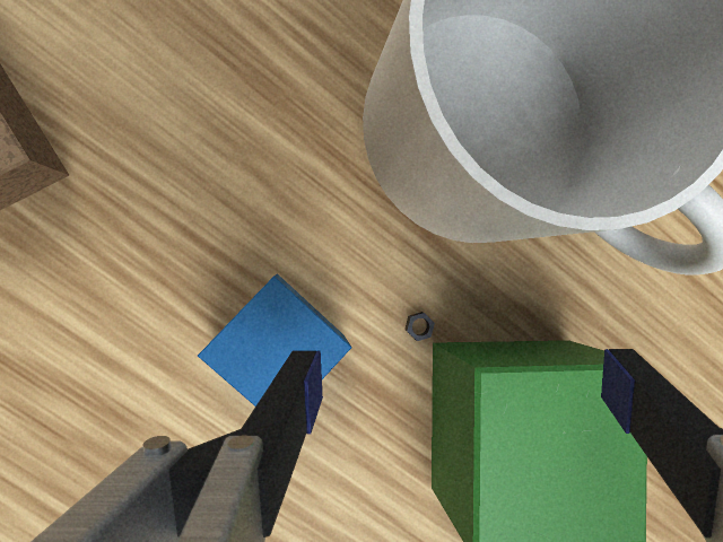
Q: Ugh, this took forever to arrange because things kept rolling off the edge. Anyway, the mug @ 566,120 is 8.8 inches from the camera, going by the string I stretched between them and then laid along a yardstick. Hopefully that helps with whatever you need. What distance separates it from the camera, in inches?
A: 8.8 inches.
